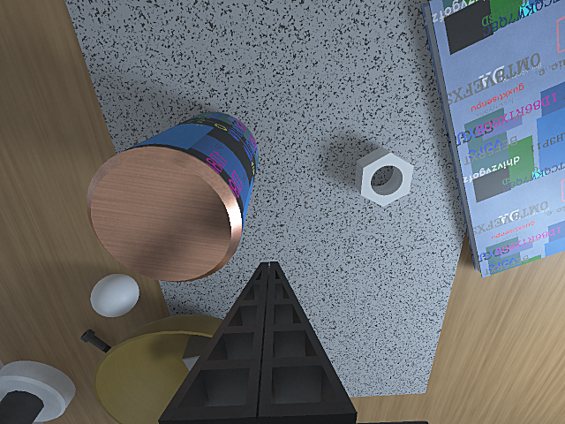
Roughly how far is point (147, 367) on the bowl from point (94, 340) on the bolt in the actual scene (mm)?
66

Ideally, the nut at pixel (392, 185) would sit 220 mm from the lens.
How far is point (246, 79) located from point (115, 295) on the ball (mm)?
217

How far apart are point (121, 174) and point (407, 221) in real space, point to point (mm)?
233

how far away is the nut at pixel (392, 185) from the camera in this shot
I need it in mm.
231

